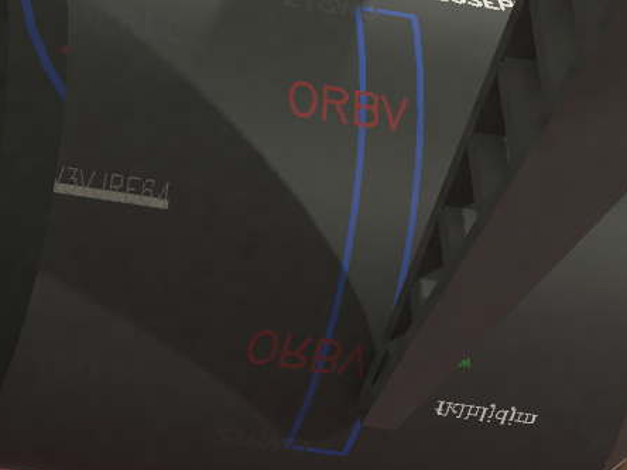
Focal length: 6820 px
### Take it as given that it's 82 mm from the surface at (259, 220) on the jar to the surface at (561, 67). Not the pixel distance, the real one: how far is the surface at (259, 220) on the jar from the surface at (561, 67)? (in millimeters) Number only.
82

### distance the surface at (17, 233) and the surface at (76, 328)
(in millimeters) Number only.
17

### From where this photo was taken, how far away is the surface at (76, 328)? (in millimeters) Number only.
990

